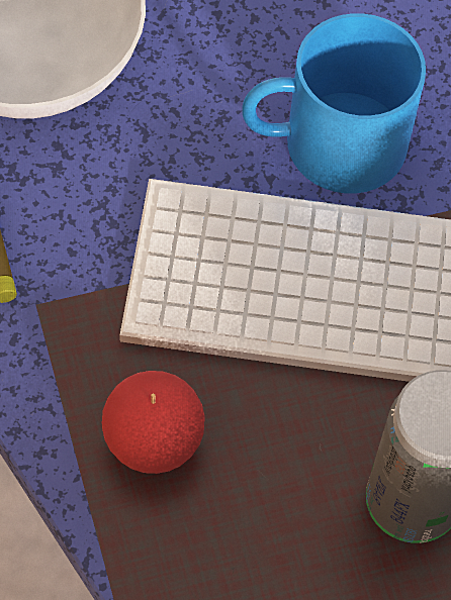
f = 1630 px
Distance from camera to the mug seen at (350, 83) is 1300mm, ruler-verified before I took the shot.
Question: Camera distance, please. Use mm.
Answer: That's 1300mm.

